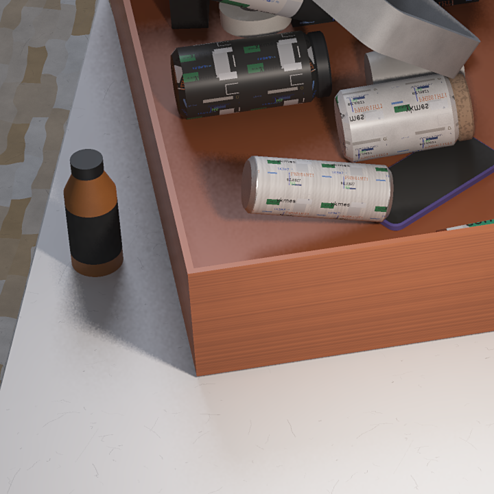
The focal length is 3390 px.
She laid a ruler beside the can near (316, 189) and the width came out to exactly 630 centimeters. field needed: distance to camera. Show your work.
630 centimeters can't be right, so I'll go by the picture.
Physical span: about 5.2 cm
Edge pixels: (315, 217), (319, 161)
Apparent span = sqrt((319 - 315)^2 + (217 - 161)^2) = 56 px
Distance from the camera = focal length * physical span / apparent span = 3390 * 5.2 / 56 = 314.8 cm
